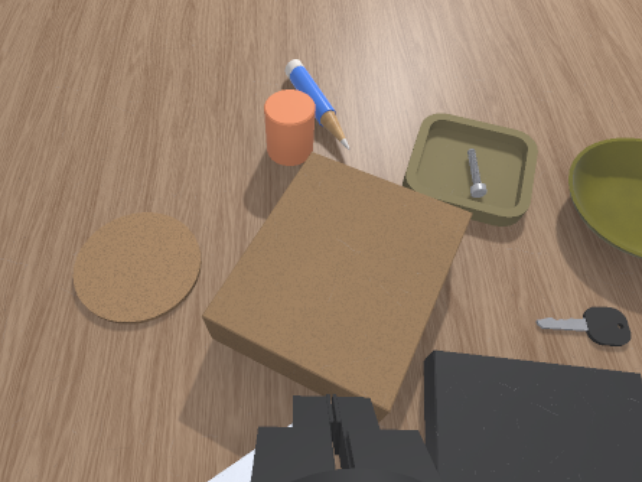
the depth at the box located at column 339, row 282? About 10.3 in.
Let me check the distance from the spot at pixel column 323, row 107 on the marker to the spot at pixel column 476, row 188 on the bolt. About 5.6 in.
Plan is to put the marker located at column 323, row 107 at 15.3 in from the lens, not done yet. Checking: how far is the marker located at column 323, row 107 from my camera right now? About 15 in.
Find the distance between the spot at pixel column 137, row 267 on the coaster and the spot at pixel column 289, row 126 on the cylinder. About 6 in.
